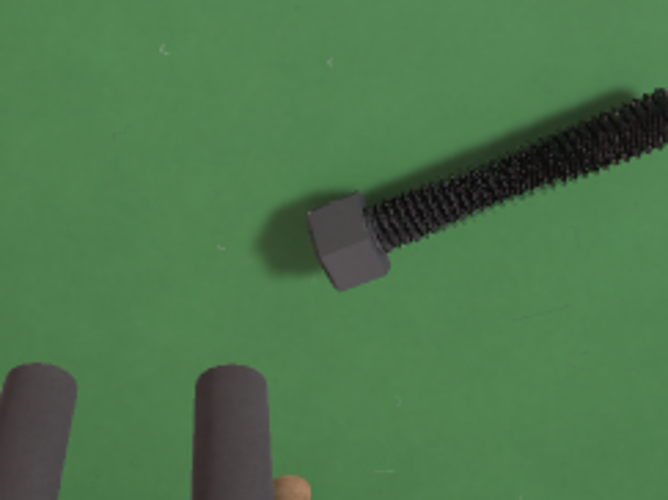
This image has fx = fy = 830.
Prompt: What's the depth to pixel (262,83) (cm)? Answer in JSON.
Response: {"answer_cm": 28.8}

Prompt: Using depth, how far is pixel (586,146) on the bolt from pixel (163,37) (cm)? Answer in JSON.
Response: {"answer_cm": 14.5}

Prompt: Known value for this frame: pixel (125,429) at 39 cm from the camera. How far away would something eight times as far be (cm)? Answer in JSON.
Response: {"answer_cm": 312}

